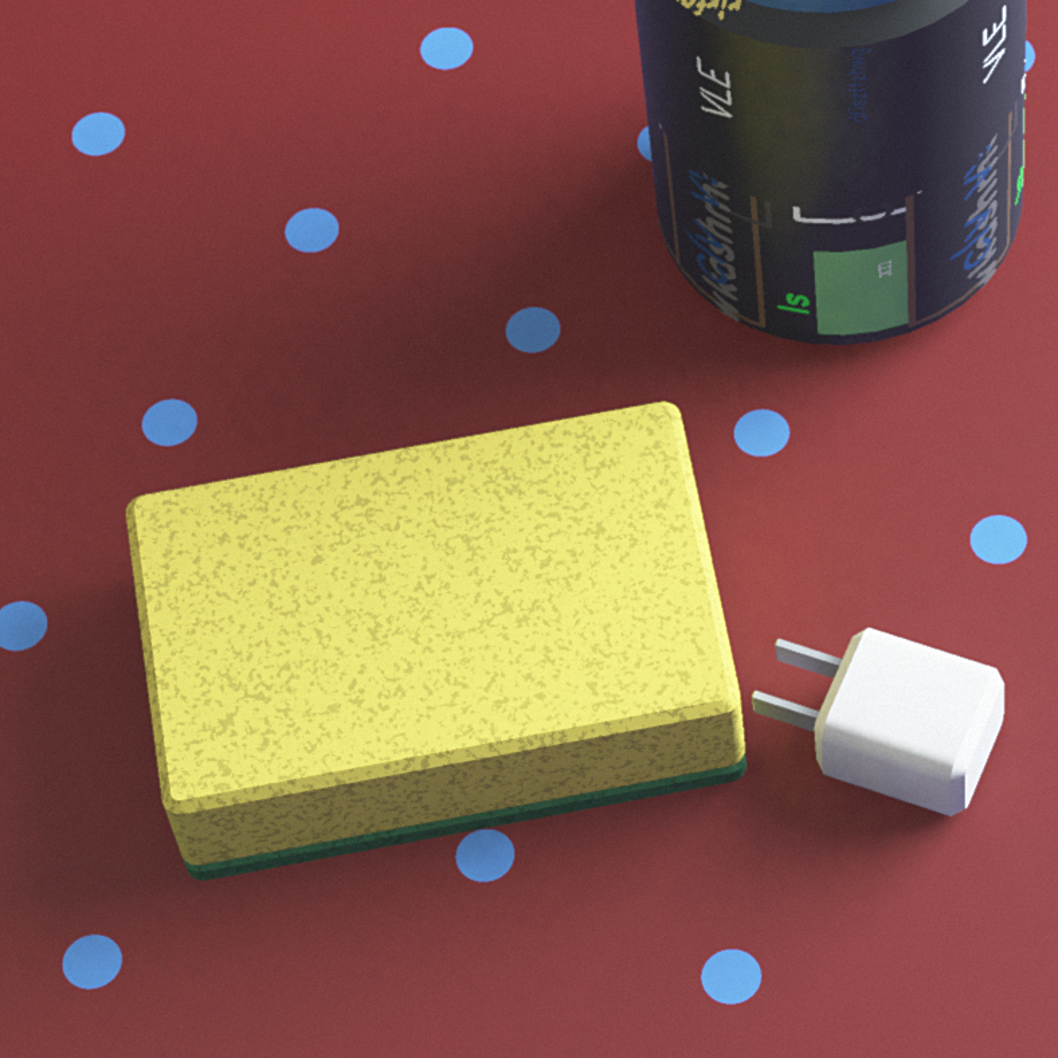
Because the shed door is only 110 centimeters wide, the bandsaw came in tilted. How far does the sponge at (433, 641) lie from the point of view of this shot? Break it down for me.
Actual size ≈ 11.2 cm
Opposite edges: (149, 692), (716, 589)
Size in pixels = √((716 - 149)² + (692 - 589)²) = 576 px
Focal length ≈ 4150 px
Distance = focal length × actual size / size in pixels = 4150 × 11.2 / 576 = 80.7 cm
